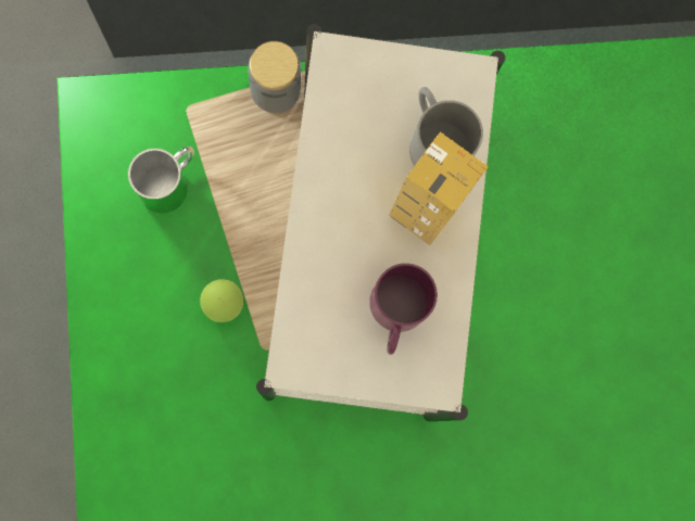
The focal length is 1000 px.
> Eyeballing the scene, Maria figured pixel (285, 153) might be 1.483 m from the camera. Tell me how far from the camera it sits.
1.719 m
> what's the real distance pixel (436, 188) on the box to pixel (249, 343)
0.595 m
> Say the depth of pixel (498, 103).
1.758 m
